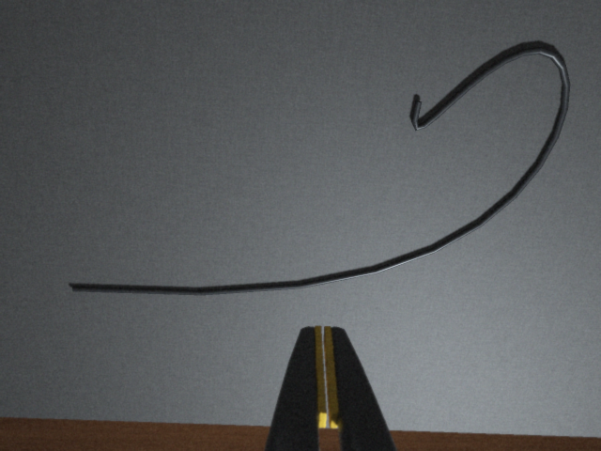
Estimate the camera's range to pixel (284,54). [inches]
around 9.3 in
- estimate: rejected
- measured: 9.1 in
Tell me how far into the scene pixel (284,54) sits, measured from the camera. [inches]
9.1 in
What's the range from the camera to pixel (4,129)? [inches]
around 9.7 in
